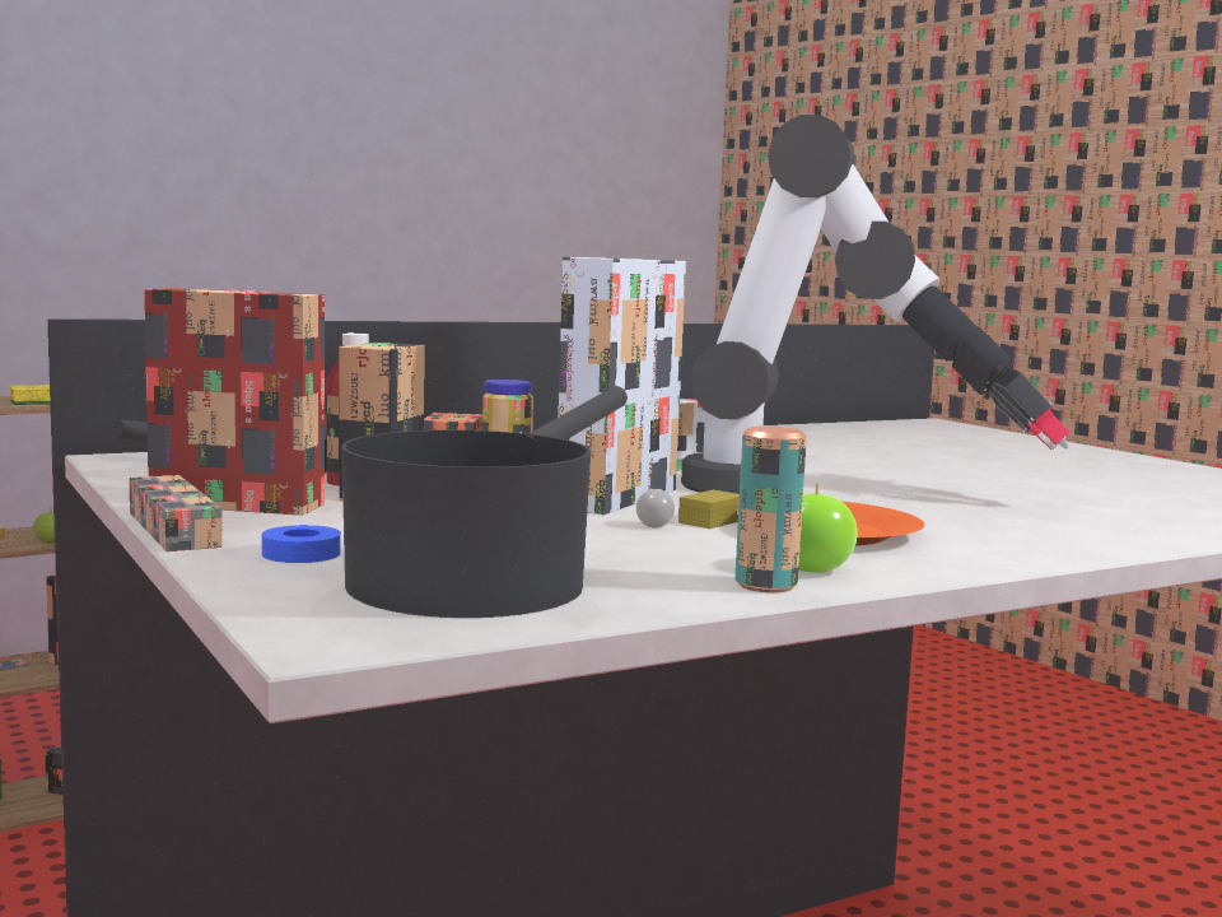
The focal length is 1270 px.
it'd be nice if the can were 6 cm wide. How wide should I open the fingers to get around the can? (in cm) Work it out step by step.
Distance from the camera ≈ 105.4 cm
Opposite edges: (739, 507), (801, 511)
Size in the image = √((801 − 739)² + (511 − 507)²) = 62 px
Real size = distance from the camera × size in the image ÷ focal length = 105.4 × 62 ÷ 1270 = 5.1 cm
